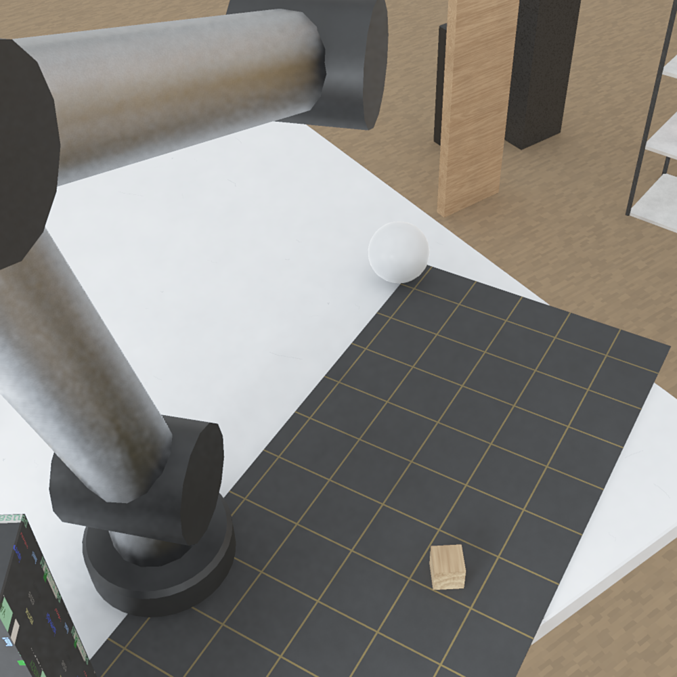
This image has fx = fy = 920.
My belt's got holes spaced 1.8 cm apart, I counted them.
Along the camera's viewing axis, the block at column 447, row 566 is 72 cm out.
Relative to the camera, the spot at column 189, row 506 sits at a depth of 65.6 cm.
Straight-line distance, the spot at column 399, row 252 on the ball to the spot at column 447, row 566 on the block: 36.4 cm.
